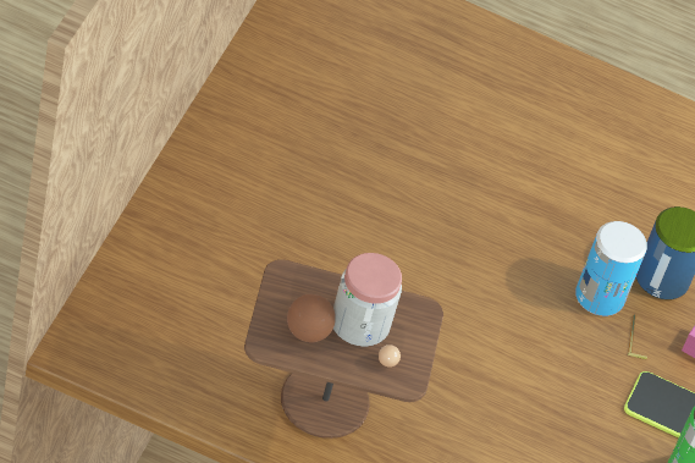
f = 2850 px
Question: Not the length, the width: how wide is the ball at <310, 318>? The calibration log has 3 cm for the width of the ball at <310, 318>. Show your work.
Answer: True size ≈ 3.0 cm (your figure)
Answer: 3.0 cm
